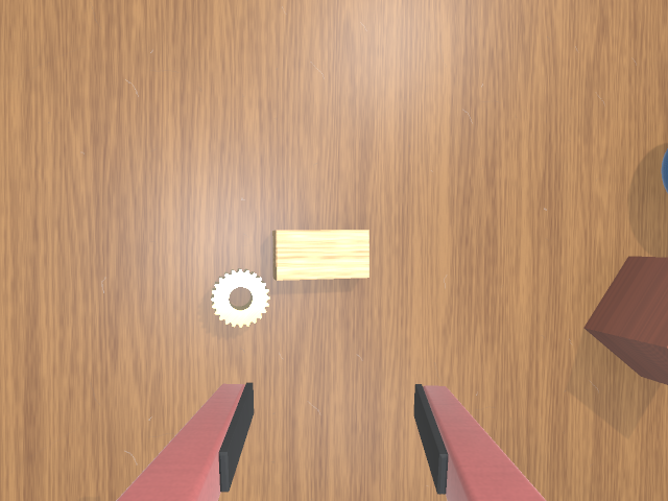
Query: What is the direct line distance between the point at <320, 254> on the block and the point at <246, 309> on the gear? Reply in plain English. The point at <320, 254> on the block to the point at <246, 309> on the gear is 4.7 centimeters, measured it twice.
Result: Measured in 3D, the distance from the point at <320, 254> on the block to the point at <246, 309> on the gear is 4.7 centimeters.
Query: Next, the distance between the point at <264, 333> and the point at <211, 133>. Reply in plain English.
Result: Going straight from the point at <264, 333> to the point at <211, 133> covers 10.9 centimeters.
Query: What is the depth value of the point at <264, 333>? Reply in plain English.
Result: Seen from the camera, the point at <264, 333> lies at a depth of 25.5 centimeters.
